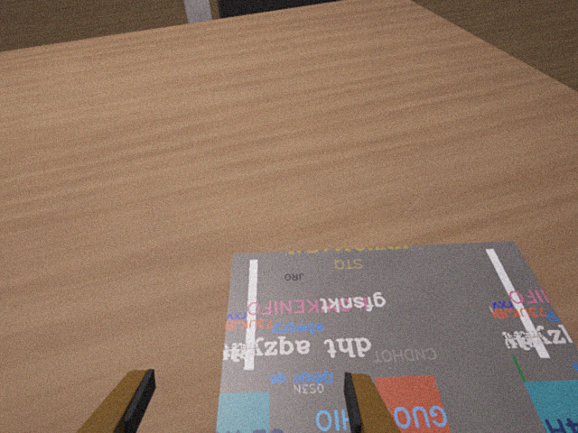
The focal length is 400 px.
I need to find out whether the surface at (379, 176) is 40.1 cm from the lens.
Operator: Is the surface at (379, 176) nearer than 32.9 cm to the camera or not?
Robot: yes
